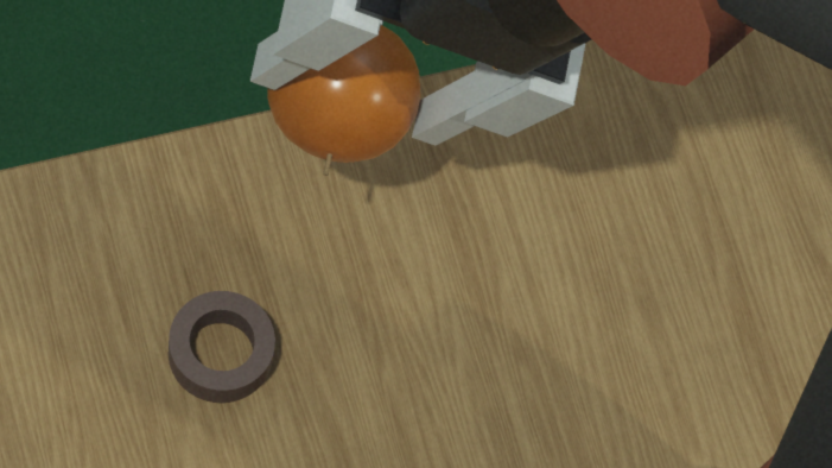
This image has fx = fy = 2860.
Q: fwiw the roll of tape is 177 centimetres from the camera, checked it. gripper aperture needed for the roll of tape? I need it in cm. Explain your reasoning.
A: Depth ≈ 177.0 cm (from the question)
Edge pixels: (169, 346), (274, 346)
Size in pixels = 274 - 169 = 105 px
Physical size = depth · size in pixels / focal length = 177.0 · 105 / 2860 = 6.5 cm
